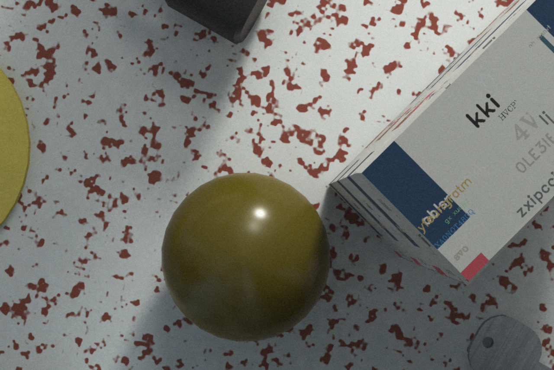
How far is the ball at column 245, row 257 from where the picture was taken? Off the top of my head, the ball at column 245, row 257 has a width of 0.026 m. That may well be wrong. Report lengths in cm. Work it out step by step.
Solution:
Physical size ≈ 5.5 cm
Edges: (161, 257), (329, 257)
Apparent size = 329 - 161 = 168 px
Focal length ≈ 1250 px
Depth = focal length · physical size / apparent size = 1250 · 5.5 / 168 = 40.9 cm
